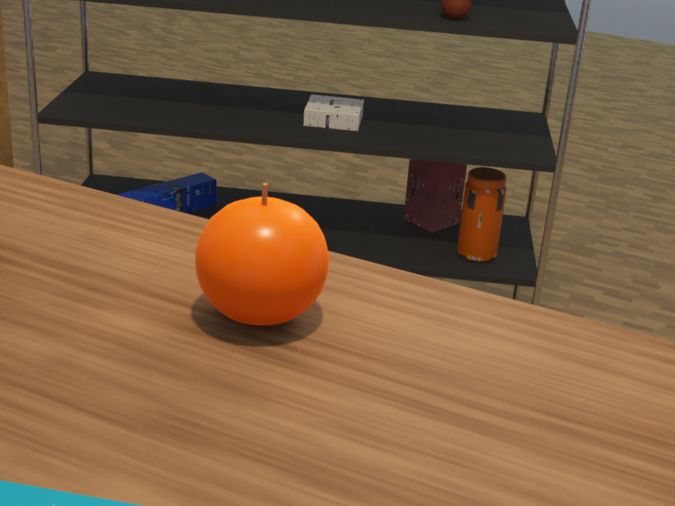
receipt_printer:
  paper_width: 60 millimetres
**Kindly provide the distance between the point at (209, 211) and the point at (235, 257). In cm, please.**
Approximately 131.3cm.

